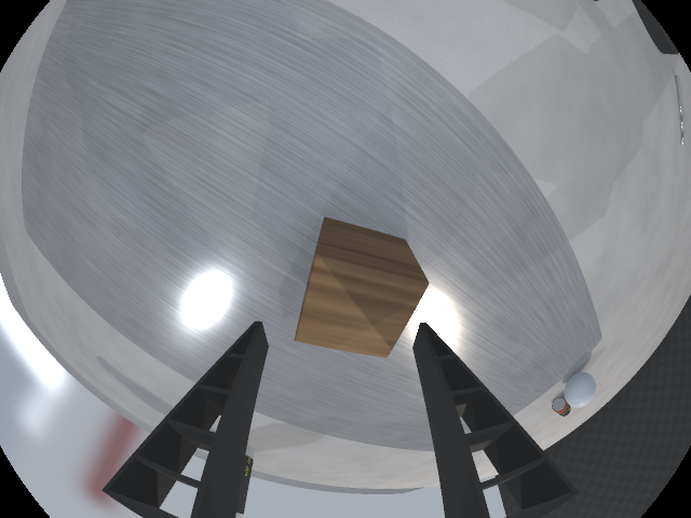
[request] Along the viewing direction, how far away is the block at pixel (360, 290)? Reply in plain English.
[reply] Approximately 6.9 centimetres.
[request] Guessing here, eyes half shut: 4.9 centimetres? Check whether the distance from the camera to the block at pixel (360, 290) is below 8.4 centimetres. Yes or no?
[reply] Yes
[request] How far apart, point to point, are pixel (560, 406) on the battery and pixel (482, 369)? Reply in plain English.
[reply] Roughly 21.7 centimetres.
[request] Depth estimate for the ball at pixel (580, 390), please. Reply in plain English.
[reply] About 14.8 centimetres from the camera.
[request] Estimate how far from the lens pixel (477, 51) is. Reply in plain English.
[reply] Looks like 6 centimetres.
